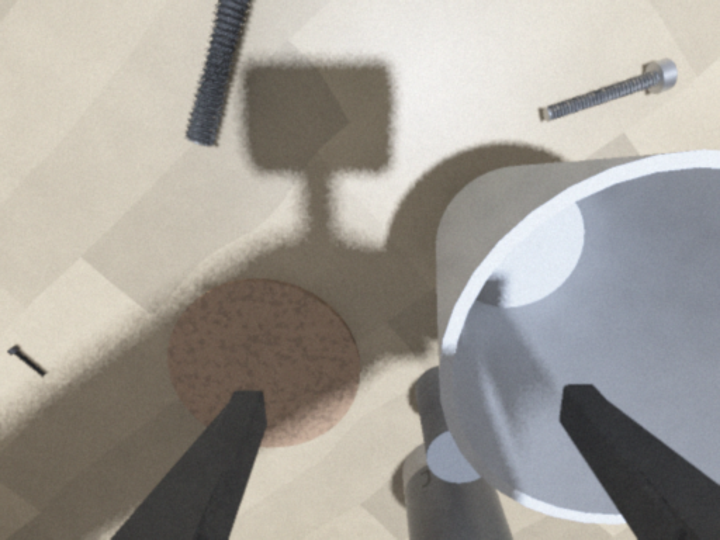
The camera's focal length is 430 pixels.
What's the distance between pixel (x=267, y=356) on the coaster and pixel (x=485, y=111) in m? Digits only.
0.143

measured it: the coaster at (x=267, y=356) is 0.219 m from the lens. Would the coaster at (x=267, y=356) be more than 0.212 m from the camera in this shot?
yes

